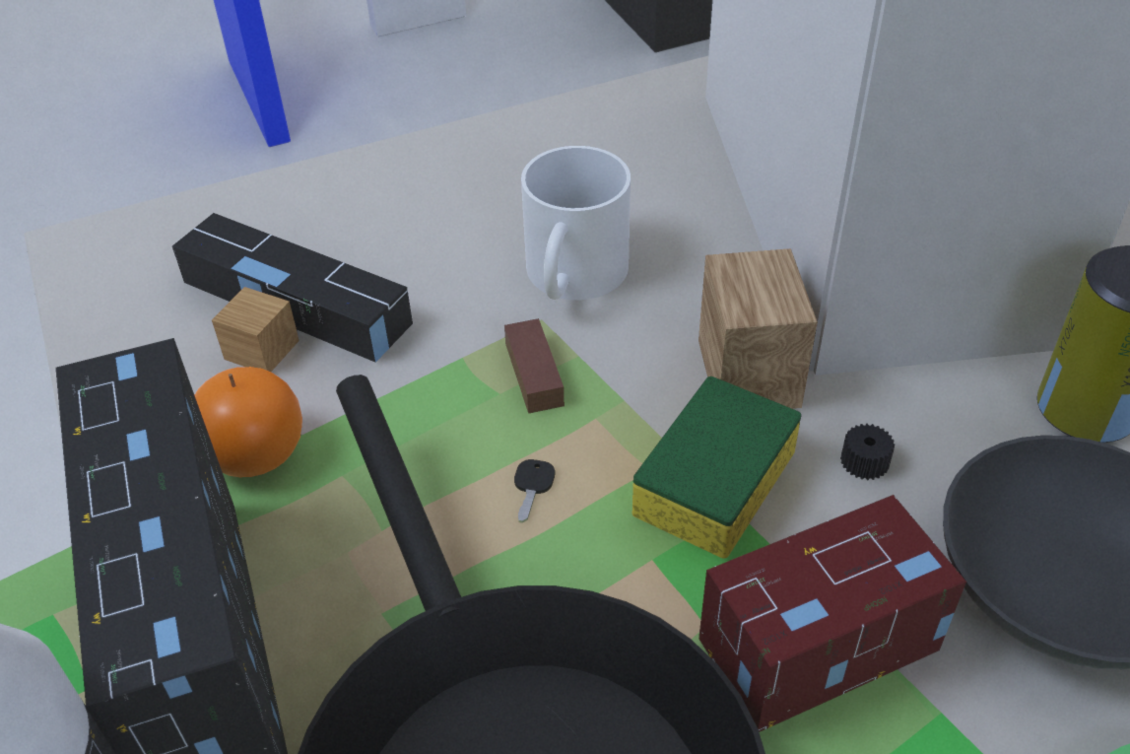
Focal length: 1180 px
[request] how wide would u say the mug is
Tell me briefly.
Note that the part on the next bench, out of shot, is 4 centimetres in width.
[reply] Probably around 8 centimetres.
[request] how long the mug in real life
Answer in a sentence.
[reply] I make the mug about 12 centimetres.
